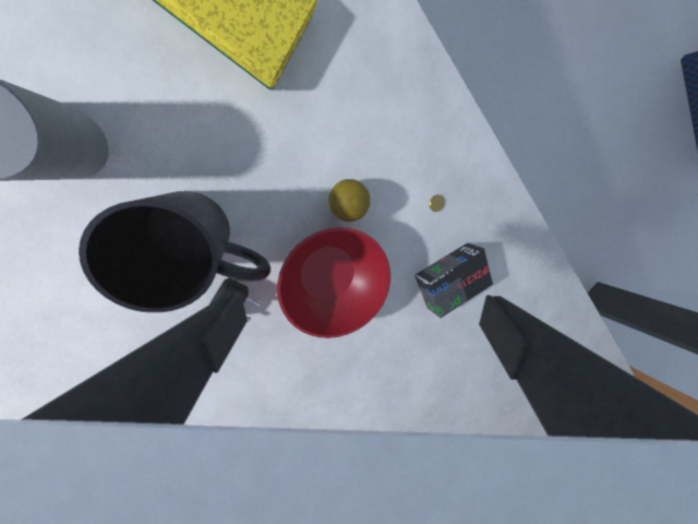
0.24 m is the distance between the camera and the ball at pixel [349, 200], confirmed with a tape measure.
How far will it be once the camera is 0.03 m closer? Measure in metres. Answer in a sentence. That would be 0.21 m.
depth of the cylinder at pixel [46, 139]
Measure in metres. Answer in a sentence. The camera sees the cylinder at pixel [46, 139] at a depth of 0.145 m.
